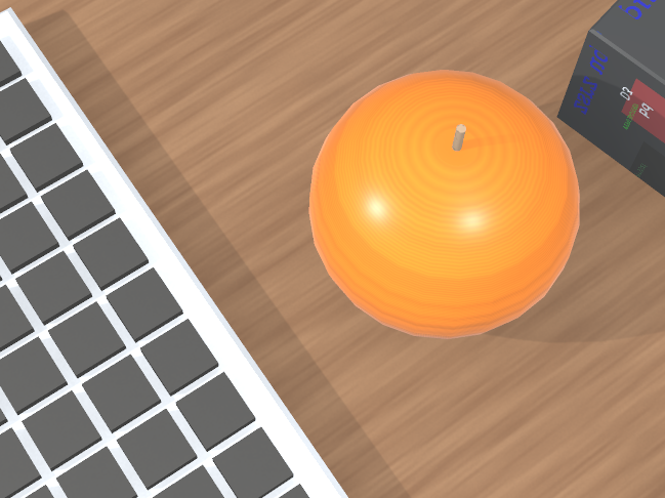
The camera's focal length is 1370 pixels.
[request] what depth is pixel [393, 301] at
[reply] Pixel [393, 301] has a depth from the camera of 14.4 inches.
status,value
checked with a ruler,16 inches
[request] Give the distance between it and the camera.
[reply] In camera coordinates, pixel [393, 301] has a depth of 16 inches.
